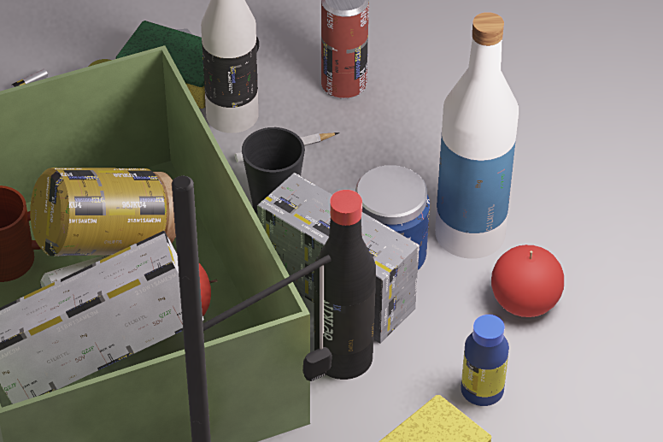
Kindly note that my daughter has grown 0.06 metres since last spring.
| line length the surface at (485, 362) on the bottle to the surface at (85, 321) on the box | 0.39 metres |
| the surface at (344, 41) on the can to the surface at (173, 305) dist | 0.49 metres |
